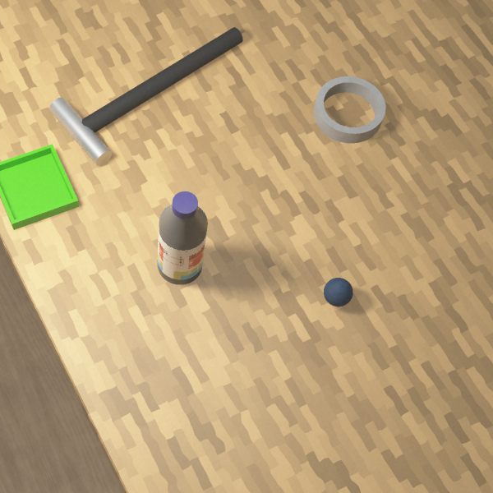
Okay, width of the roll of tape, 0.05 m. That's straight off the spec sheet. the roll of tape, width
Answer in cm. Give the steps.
Physical span ≈ 5.0 cm (given)
No estimate is needed, so the answer is 5.0 cm.
